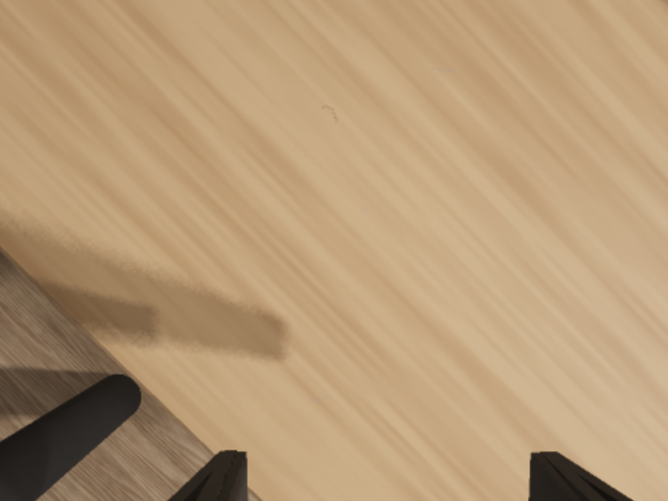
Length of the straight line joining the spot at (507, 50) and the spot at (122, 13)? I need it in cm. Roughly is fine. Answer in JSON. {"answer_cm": 12}
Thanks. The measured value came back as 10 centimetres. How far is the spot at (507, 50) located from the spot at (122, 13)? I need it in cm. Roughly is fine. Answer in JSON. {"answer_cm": 10}
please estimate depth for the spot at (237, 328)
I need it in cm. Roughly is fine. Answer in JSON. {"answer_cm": 15}
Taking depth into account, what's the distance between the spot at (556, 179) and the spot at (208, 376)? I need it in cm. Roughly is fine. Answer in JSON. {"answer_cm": 11}
